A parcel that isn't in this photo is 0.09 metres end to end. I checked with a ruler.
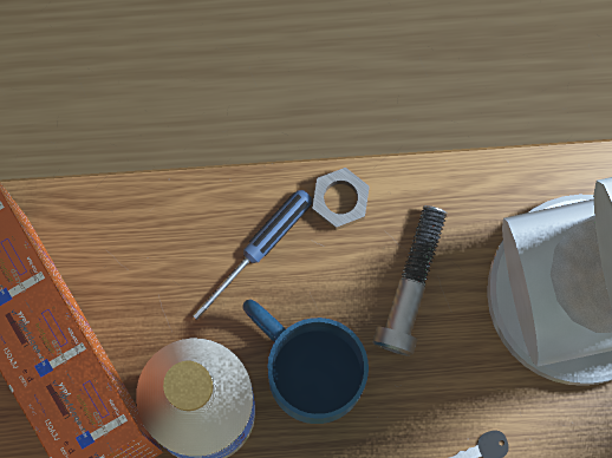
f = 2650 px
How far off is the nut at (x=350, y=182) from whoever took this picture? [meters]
1.92
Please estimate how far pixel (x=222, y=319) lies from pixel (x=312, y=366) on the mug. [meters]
0.07
